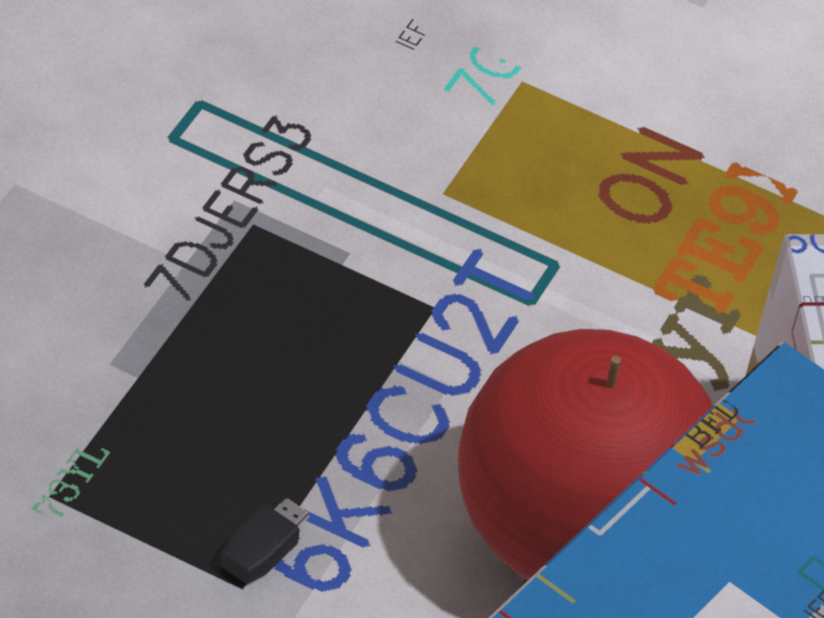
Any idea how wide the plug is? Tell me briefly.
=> Looks like 14 mm.
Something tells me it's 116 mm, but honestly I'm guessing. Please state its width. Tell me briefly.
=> 14 mm
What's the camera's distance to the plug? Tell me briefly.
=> I'd estimate 988 mm.
